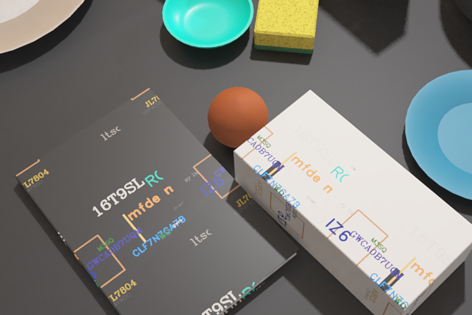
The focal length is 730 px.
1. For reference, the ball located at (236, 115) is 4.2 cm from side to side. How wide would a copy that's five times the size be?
21 cm.
